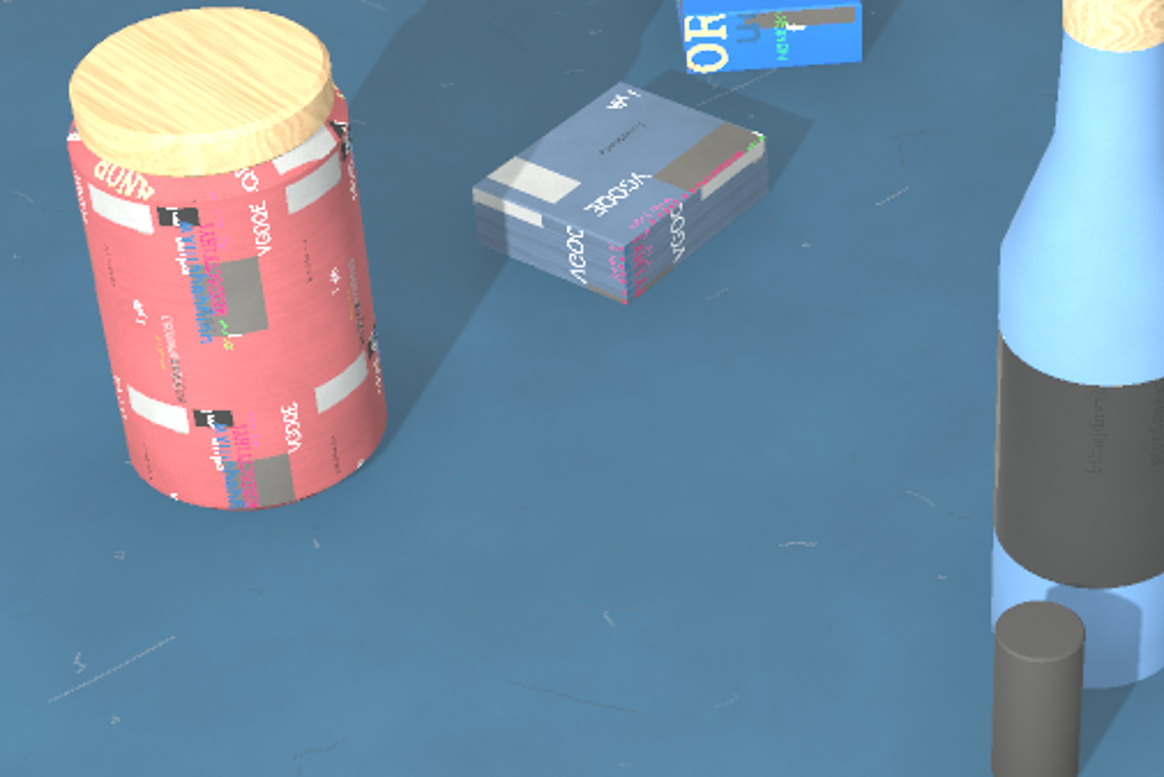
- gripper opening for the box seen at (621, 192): 3.5 inches
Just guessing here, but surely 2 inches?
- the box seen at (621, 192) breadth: 3.5 inches
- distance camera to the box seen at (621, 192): 41.5 inches
